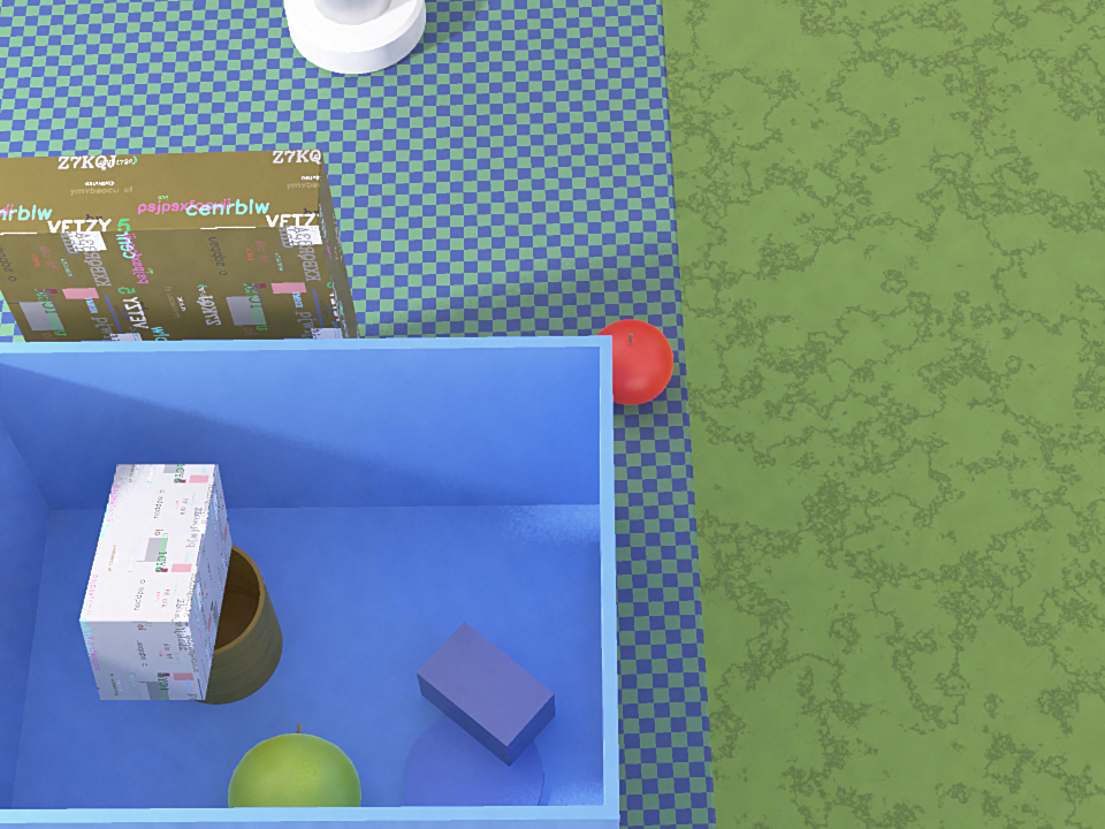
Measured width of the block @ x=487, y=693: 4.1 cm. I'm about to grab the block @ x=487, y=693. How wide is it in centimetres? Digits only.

4.1

